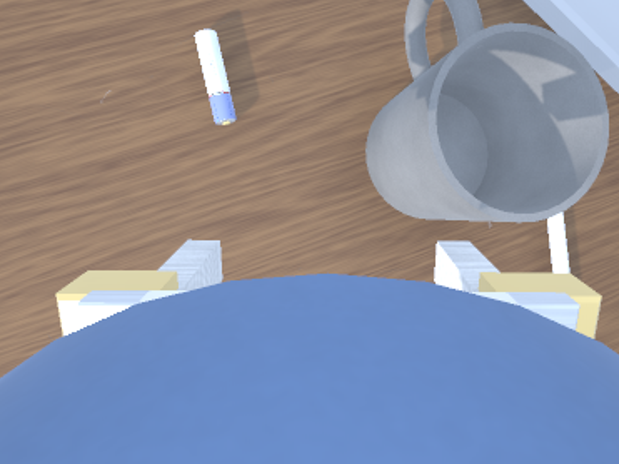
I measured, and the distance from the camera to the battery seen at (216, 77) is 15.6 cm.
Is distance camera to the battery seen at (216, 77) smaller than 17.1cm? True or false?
true
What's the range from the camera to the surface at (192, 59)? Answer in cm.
about 16.2cm
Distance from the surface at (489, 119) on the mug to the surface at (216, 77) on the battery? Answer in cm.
about 11cm
